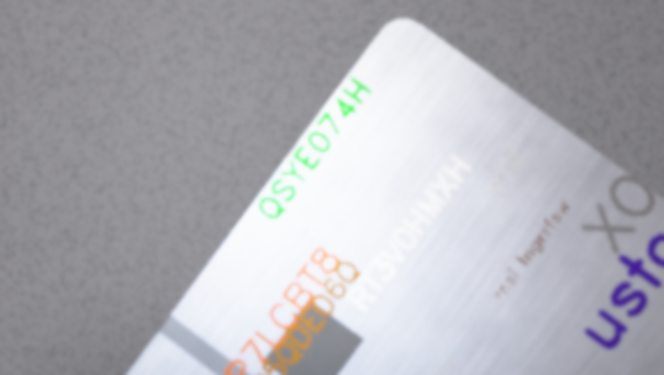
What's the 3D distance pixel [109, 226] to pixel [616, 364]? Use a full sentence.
From pixel [109, 226] to pixel [616, 364] it is 209 mm.

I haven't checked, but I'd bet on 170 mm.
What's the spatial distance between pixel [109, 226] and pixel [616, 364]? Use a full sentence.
Taking depth into account, pixel [109, 226] and pixel [616, 364] are 209 mm apart.

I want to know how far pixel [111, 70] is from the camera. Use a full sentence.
The distance from the camera to pixel [111, 70] is 266 mm.

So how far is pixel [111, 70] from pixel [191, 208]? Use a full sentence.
The Euclidean distance from pixel [111, 70] to pixel [191, 208] measures 66 mm.

